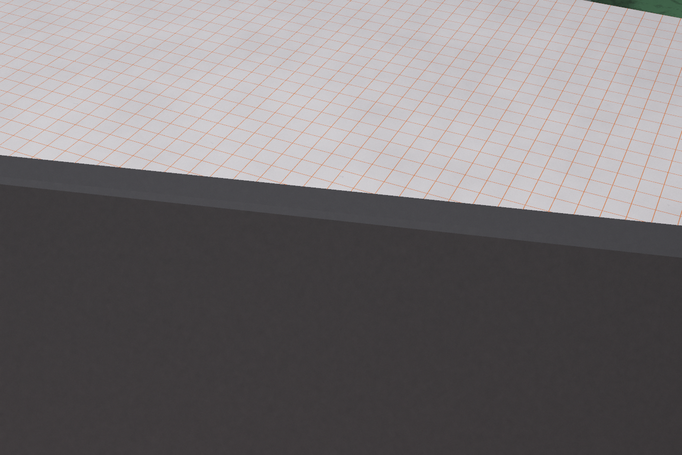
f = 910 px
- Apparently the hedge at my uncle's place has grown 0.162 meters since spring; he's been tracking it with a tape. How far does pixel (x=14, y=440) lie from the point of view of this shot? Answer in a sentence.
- Its depth is about 0.245 meters.
